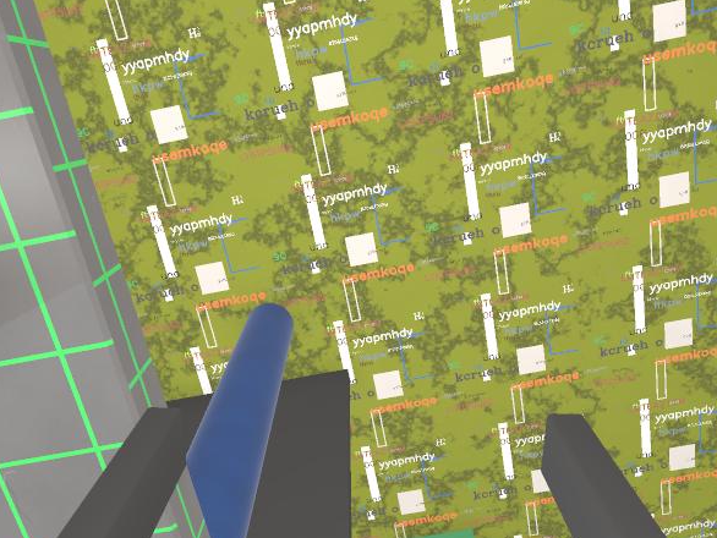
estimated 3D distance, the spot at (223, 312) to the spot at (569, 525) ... 38.2 inches
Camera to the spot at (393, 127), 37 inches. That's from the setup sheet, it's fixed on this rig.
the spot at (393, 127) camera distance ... 37 inches
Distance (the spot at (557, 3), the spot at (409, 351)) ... 25.7 inches
